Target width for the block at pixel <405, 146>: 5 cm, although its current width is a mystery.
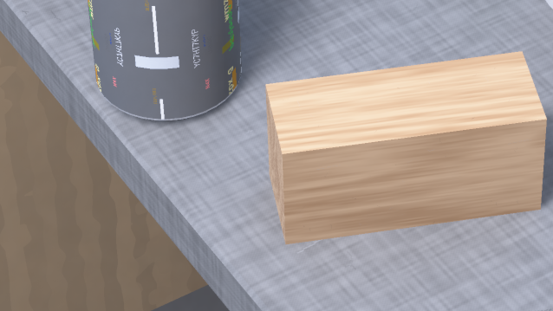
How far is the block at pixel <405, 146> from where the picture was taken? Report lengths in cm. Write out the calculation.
Actual size: about 6.8 cm
Edge pixels: (397, 67), (418, 225)
Size in pixels = sqrt((418 - 397)^2 + (225 - 67)^2) = 159 px
Focal length: about 2370 px
Distance from the camera = focal length * actual size / size in pixels = 2370 * 6.8 / 159 = 101.4 cm
